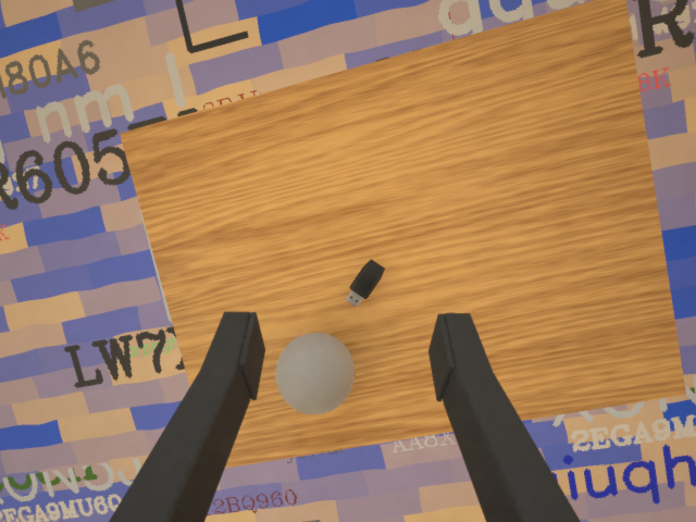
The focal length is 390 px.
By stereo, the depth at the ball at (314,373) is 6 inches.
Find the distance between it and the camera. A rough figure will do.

6 inches

